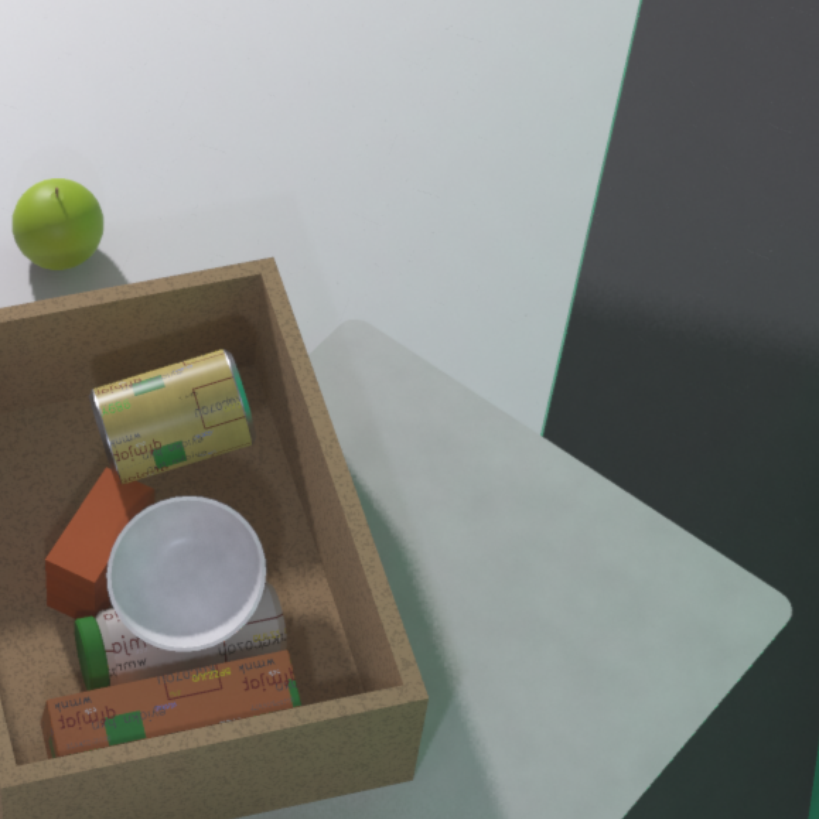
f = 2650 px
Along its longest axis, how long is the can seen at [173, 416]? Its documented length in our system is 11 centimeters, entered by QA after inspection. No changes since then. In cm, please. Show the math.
Real size ≈ 11.0 cm (given)
There's nothing to calculate: the length is 11.0 cm.
